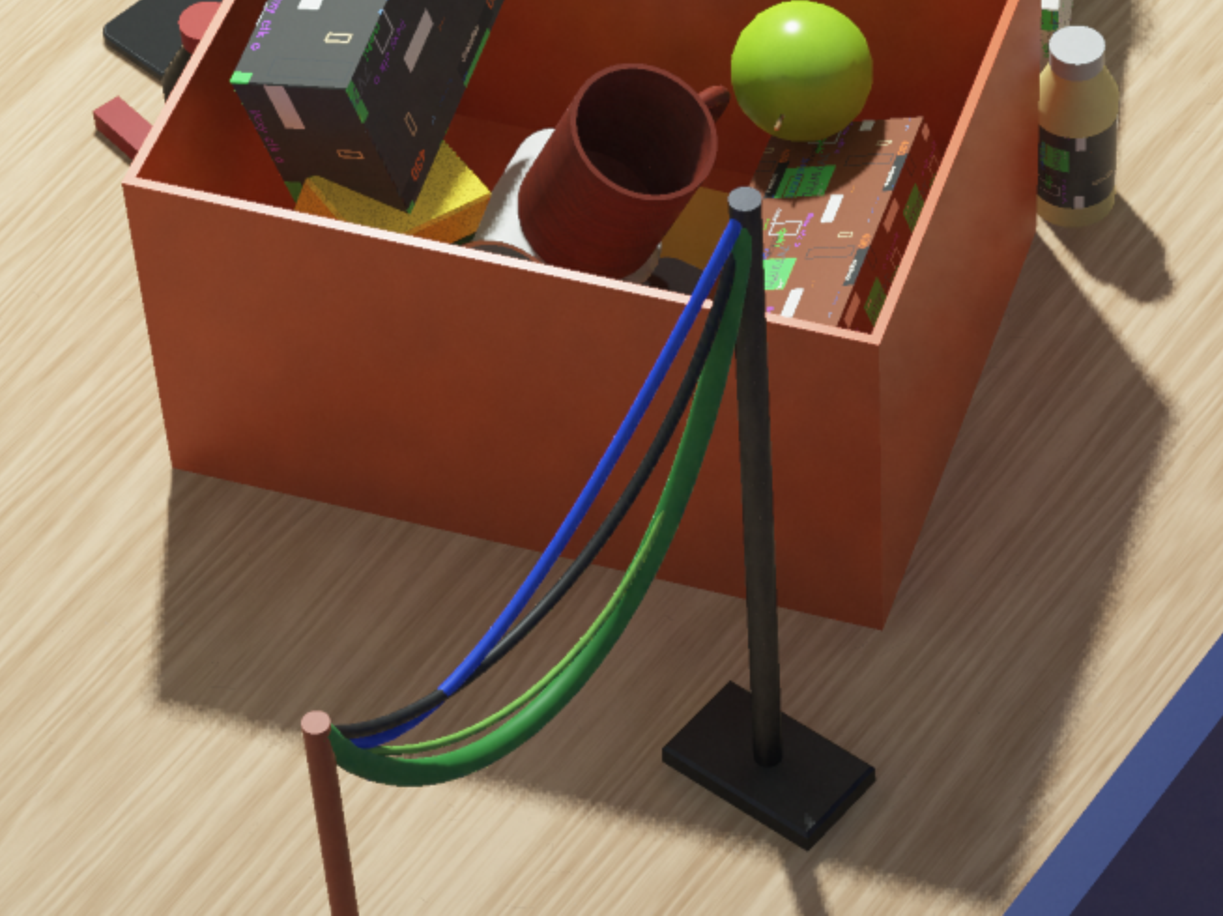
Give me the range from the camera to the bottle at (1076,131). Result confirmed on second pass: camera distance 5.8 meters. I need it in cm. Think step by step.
Depth ~ 580.0 cm (given)
There's nothing to calculate: the depth is 580.0 cm.
